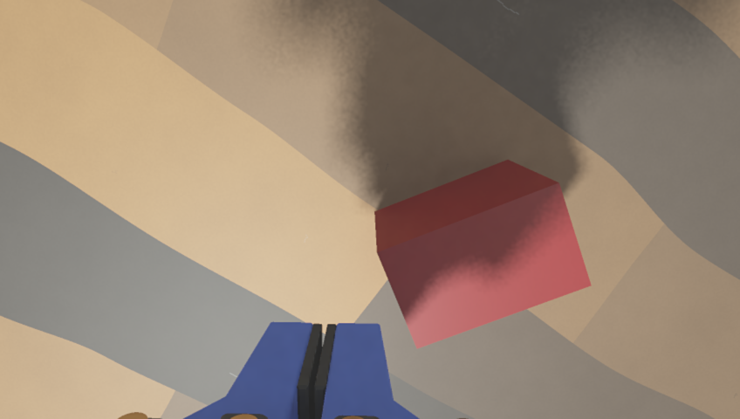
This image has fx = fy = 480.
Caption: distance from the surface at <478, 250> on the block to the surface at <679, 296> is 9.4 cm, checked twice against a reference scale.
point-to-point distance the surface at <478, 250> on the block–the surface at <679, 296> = 9.4 cm
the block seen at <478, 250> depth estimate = 11.4 cm
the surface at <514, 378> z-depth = 16.9 cm
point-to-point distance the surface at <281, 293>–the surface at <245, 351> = 2.5 cm
